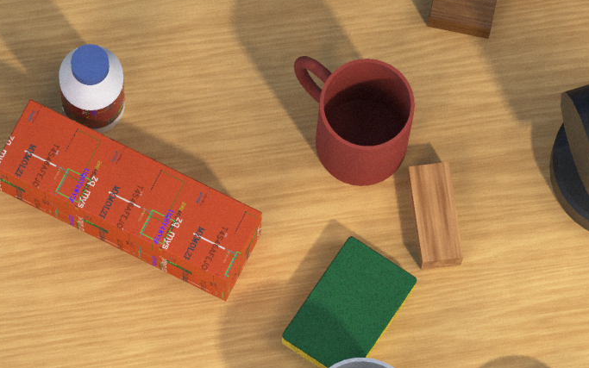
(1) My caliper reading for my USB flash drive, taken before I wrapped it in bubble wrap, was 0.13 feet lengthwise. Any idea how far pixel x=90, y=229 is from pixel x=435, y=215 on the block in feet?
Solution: 0.9
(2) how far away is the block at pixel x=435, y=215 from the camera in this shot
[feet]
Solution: 10.3
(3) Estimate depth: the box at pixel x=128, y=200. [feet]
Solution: 10.2
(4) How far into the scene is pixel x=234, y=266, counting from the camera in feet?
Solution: 10.1
